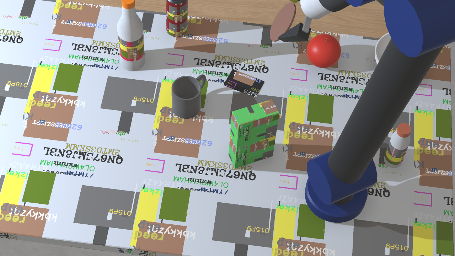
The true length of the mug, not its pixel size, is 0.1m.
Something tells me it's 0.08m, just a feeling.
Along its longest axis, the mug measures 0.1m.
